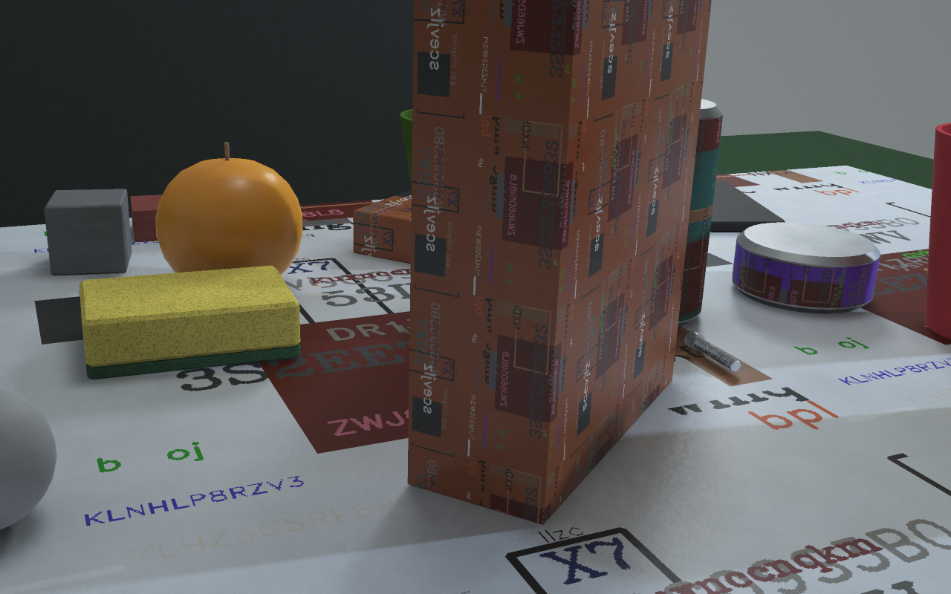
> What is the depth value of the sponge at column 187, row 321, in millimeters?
Around 496 mm.
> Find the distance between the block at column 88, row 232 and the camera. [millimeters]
It's roughly 627 mm from the lens.
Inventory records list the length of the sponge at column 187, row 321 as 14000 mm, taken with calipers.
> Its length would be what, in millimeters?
About 100 mm, going by the photo. Is 14000 mm a typo?
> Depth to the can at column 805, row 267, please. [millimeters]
Its depth is about 602 mm.
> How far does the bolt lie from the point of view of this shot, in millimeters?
The bolt sits about 535 mm away.
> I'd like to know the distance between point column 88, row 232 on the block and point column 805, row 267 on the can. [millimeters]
approx 426 mm
